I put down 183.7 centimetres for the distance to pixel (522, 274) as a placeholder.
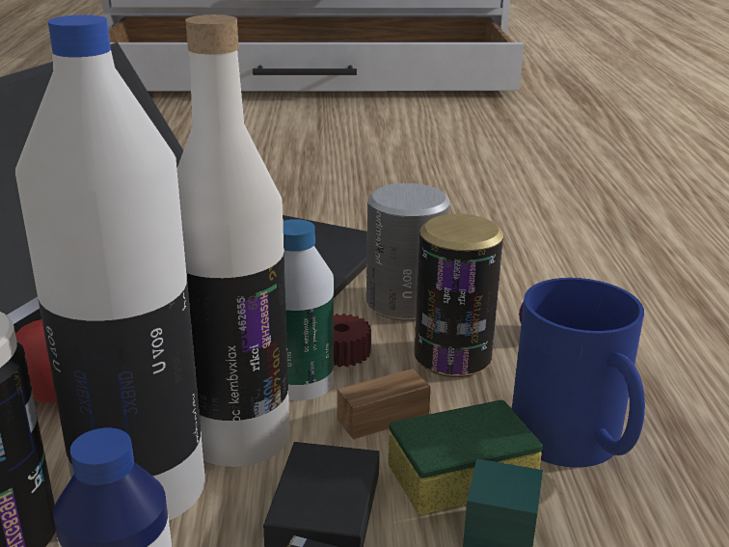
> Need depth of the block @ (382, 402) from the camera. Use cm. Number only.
65
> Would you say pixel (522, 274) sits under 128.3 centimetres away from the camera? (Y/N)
Y
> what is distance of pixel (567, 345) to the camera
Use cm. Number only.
58.7
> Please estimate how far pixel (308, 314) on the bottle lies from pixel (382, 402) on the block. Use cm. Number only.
8.7
